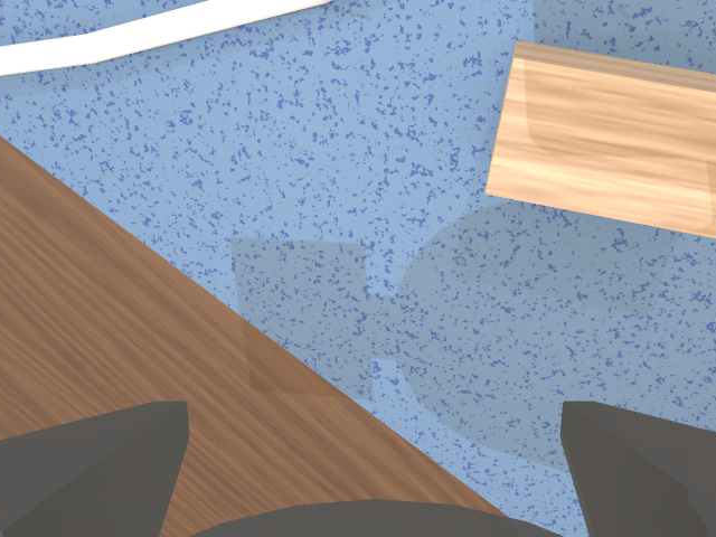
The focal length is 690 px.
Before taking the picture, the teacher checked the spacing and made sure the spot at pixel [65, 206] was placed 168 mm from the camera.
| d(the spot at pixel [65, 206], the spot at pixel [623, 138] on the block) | 126 mm |
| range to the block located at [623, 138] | 114 mm |
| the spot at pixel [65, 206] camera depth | 168 mm |
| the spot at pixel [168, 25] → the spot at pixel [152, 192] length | 40 mm |
